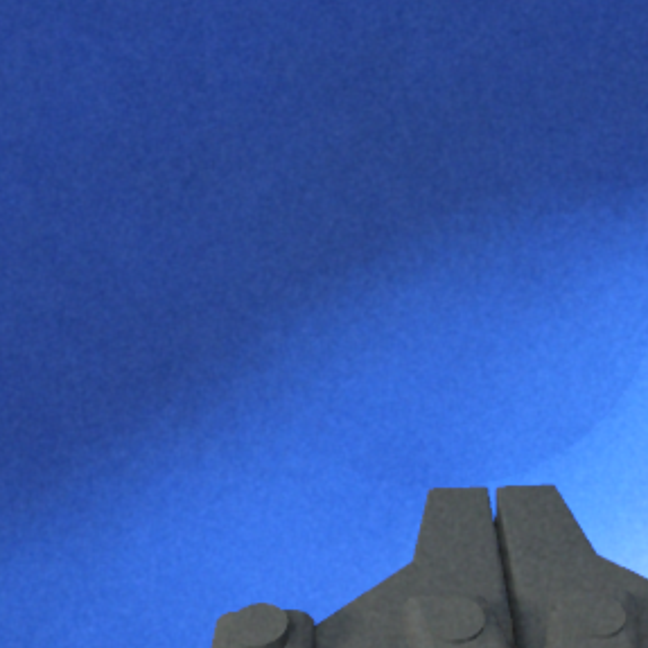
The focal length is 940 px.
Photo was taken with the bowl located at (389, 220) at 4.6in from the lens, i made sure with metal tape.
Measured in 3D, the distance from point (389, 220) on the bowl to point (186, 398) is 1.4in.
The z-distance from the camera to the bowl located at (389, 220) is 4.6in.
